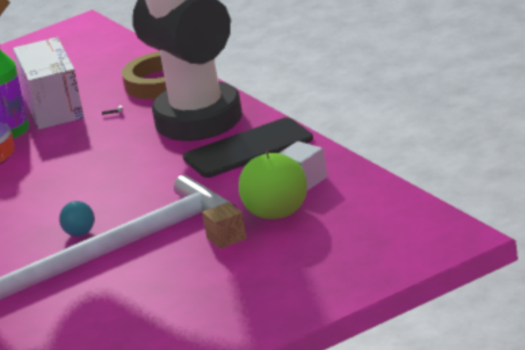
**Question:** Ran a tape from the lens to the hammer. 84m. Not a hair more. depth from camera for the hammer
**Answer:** Roughly 2.78m. The 84m figure must have the wrong number or unit.

